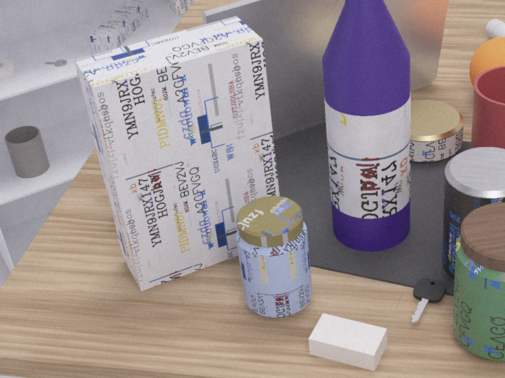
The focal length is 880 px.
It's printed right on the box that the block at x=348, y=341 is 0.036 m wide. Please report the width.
0.036 m.
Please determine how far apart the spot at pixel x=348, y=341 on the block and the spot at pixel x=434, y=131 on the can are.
0.303 m.
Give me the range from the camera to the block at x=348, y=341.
0.721 m.
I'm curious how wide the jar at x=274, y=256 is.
0.059 m.
